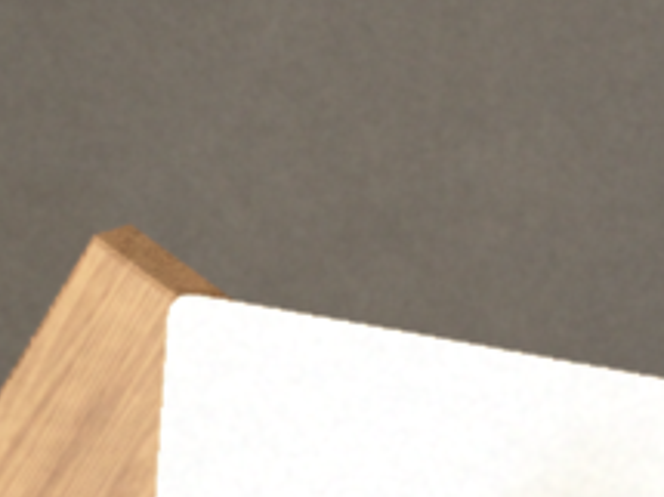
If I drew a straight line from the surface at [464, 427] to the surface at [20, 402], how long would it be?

186 mm

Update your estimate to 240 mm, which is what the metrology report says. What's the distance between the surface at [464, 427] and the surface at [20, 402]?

240 mm

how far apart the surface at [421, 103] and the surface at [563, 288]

387 mm

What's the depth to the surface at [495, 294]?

1379 mm

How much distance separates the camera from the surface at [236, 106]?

1457 mm

